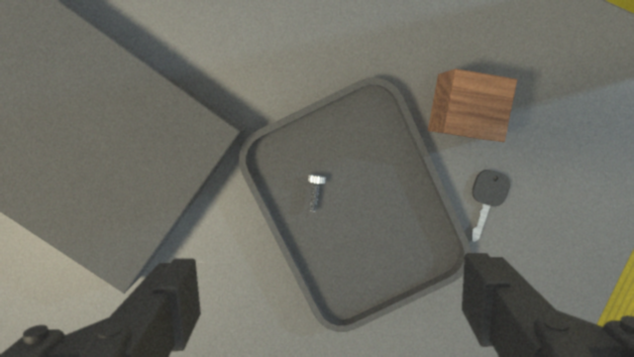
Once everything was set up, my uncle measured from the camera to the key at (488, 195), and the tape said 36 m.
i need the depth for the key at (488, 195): Roughly 35.6 cm. The 36 m figure must have the wrong number or unit.
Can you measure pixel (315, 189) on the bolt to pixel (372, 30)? 11.8 cm
